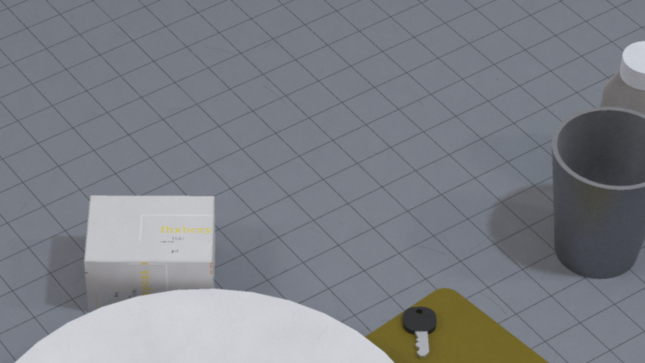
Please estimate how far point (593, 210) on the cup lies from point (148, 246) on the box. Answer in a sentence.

The 3D distance between point (593, 210) on the cup and point (148, 246) on the box comes to 25.7 cm.

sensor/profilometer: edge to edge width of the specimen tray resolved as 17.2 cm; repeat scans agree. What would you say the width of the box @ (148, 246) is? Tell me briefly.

Edge to edge, the box @ (148, 246) spans 7.5 cm.

